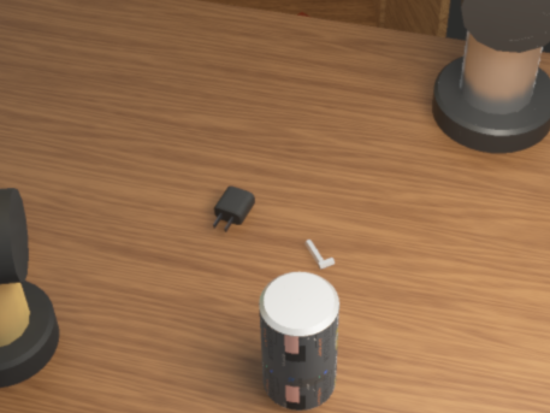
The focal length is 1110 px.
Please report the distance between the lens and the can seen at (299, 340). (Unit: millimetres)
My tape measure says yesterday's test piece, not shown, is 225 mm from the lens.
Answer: 891
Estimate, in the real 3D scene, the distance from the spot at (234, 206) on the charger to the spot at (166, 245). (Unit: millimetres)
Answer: 78
